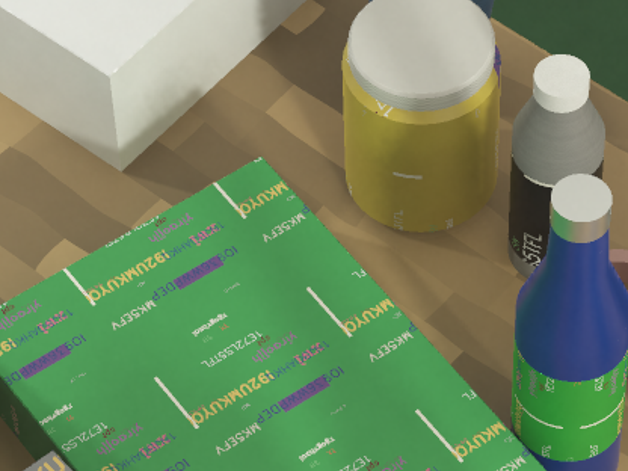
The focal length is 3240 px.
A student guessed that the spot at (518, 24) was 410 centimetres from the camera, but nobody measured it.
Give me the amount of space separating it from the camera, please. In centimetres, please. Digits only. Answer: 317
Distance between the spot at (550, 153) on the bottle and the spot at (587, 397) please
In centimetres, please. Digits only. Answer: 15
